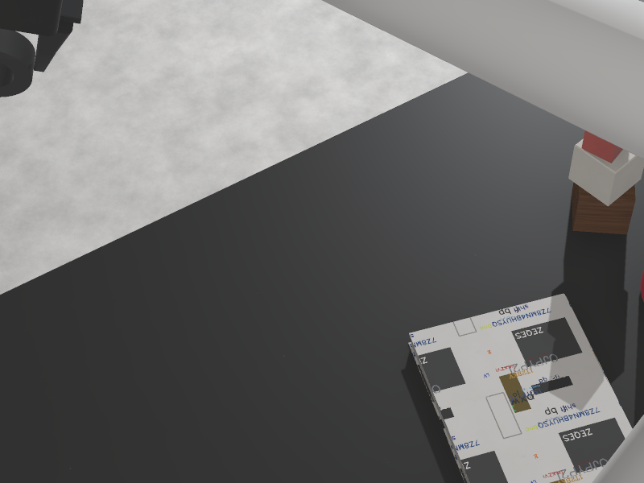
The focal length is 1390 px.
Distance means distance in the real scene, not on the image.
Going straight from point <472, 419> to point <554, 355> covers 0.084 meters.
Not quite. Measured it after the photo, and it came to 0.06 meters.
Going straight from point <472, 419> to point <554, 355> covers 0.06 meters.
